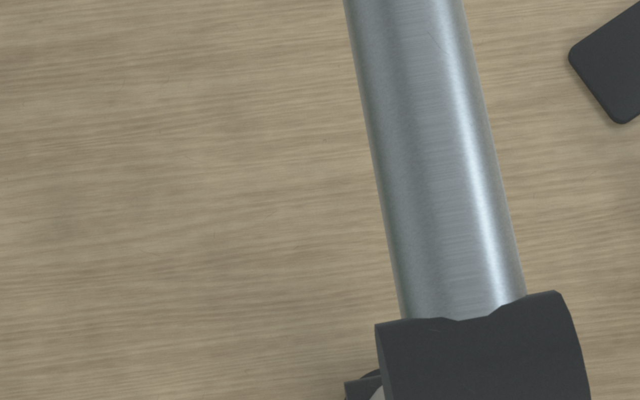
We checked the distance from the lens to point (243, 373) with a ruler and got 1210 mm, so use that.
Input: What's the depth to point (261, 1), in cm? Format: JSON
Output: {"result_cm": 126}
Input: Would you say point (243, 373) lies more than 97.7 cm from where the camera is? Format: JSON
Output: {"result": true}
